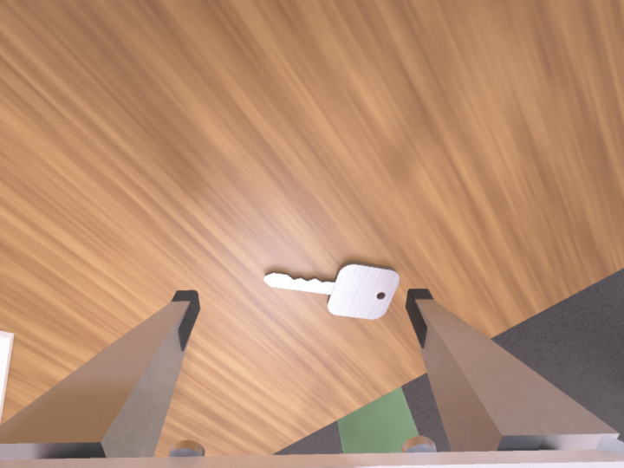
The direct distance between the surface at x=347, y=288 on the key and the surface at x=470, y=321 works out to 6.8 centimetres.
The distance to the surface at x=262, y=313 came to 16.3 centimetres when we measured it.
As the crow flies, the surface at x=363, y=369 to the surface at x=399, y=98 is 13.1 centimetres.
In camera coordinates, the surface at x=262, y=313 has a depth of 16.3 centimetres.
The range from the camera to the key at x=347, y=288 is 15.7 centimetres.
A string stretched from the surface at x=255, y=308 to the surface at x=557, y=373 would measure 186.9 centimetres.
